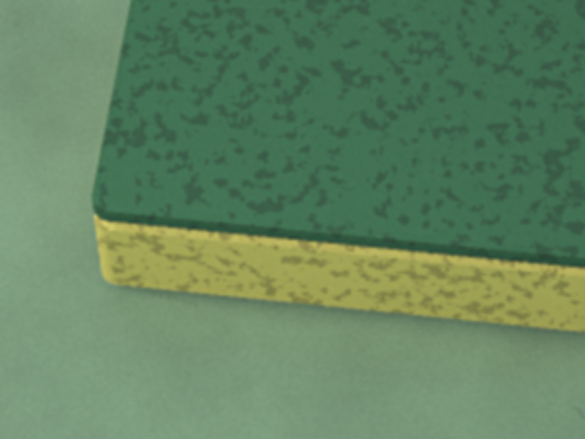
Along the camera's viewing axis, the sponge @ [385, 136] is 13.9 inches out.
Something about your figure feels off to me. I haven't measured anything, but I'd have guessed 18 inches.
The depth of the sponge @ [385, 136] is 13.9 inches.
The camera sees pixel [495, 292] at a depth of 14 inches.
